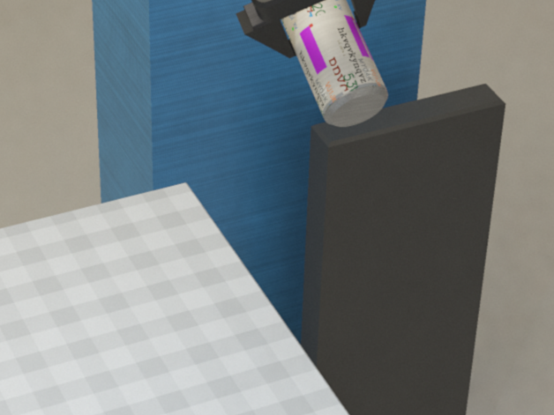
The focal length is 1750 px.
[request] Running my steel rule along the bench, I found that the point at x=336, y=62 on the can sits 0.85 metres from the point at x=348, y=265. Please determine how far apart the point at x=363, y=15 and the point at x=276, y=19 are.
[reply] approximately 0.11 metres
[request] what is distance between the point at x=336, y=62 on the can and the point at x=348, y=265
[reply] 0.85 metres
